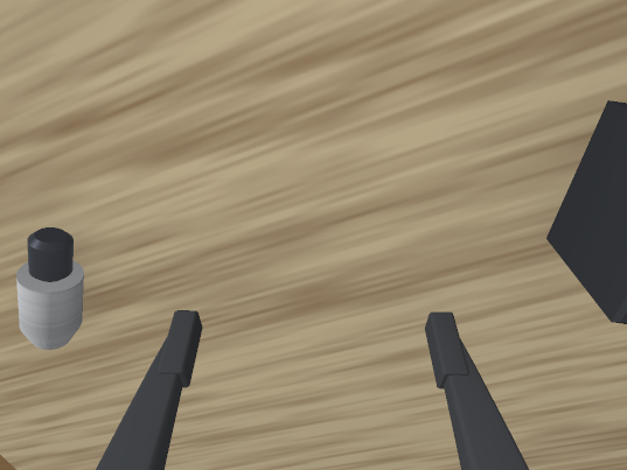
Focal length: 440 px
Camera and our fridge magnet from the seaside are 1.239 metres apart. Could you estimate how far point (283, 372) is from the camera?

The depth is 0.155 metres.

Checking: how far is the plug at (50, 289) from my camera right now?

It's 0.126 metres away.

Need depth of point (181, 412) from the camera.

0.17 metres.

